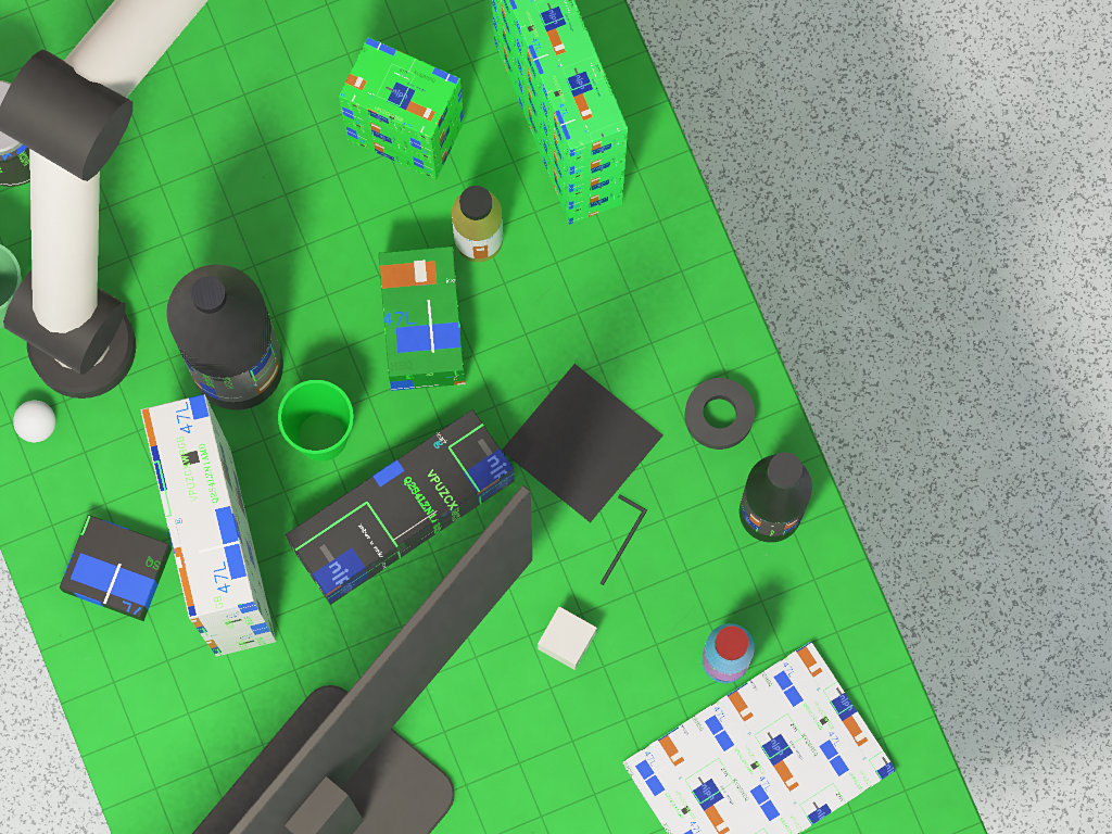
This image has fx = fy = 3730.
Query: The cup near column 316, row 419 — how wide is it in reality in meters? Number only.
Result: 0.08
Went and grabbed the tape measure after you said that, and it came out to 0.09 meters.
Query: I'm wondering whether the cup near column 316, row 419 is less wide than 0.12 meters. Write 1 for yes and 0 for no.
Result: 1
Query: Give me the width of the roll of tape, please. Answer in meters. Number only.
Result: 0.08
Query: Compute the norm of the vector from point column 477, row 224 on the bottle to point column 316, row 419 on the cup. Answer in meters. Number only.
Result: 0.3
